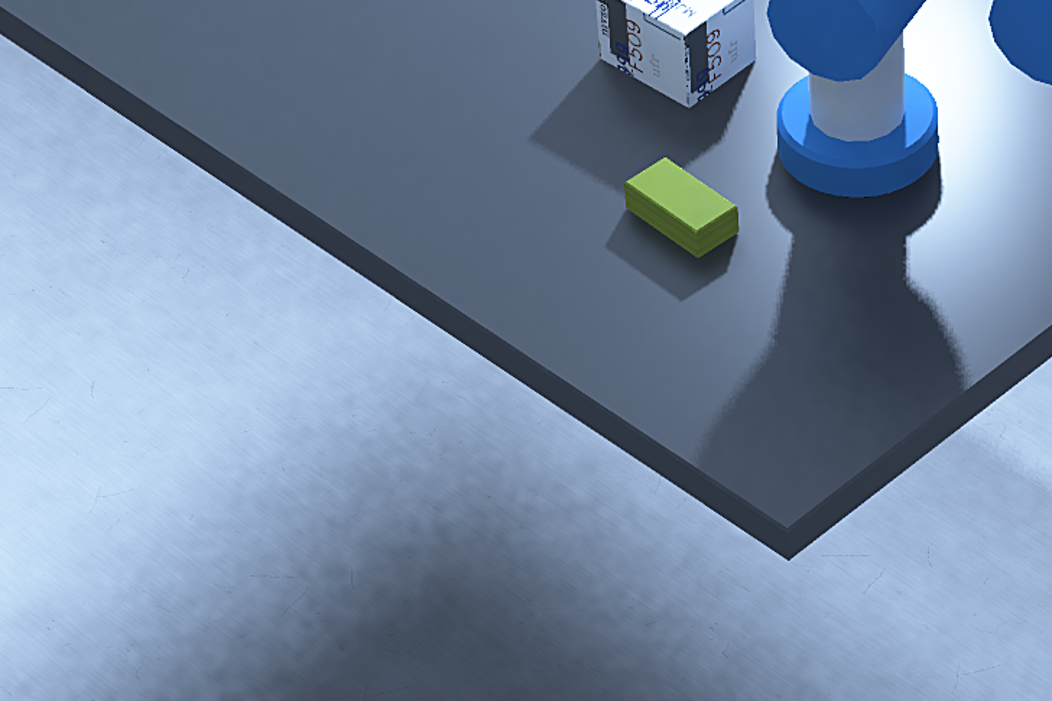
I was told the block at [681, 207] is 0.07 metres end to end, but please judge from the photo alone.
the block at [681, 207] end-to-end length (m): 0.08
